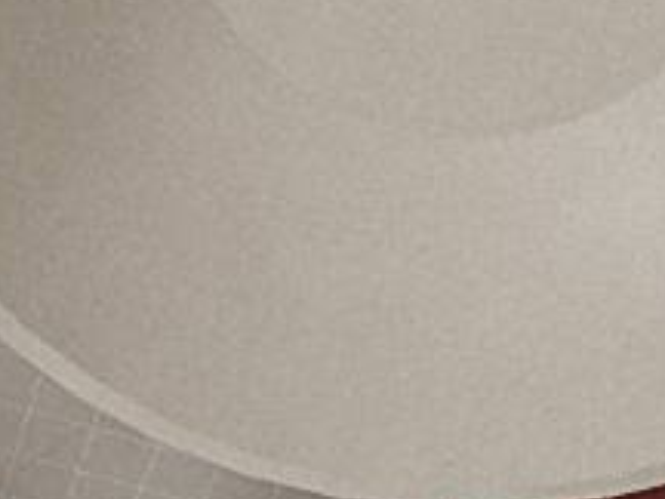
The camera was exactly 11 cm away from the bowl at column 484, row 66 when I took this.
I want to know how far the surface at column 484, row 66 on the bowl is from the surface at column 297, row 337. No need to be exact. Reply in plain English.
It comes to 3 cm.

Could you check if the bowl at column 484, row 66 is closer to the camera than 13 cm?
Yes.

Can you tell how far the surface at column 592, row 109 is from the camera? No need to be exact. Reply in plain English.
That's 11 cm.

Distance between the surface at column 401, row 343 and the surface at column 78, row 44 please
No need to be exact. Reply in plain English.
Straight line: 3 cm.

